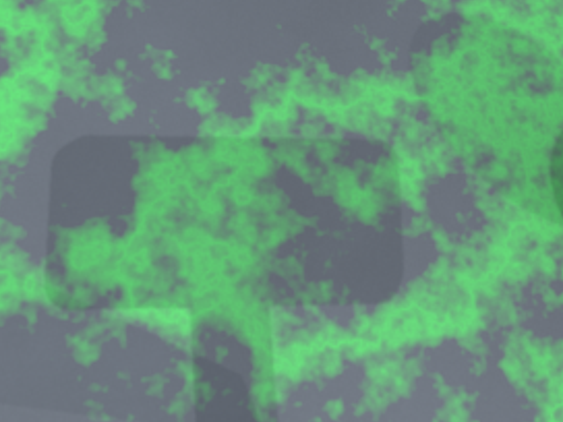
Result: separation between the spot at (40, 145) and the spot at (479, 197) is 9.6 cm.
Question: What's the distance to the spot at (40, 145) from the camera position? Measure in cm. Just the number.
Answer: 17.2

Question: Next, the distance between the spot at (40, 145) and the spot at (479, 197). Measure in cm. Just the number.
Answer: 9.6

